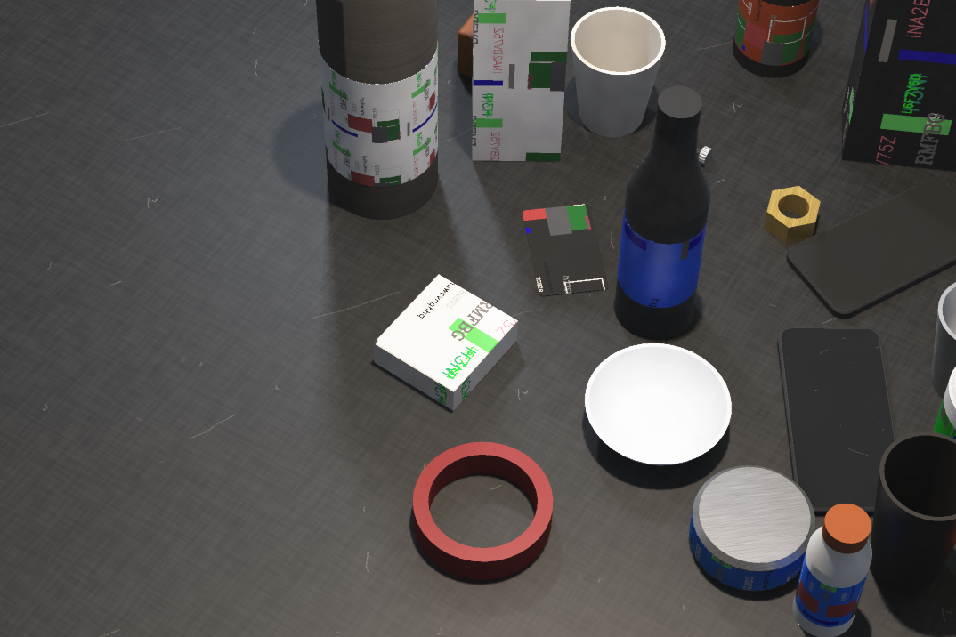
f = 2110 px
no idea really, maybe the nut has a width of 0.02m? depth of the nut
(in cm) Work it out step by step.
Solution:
Actual size ≈ 3.8 cm
Endpoints: (767, 209), (816, 220)
Size in pixels = √((816 − 767)² + (220 − 209)²) = 50 px
Depth = focal length × actual size ÷ size in pixels = 2110 × 3.8 ÷ 50 = 160.4 cm
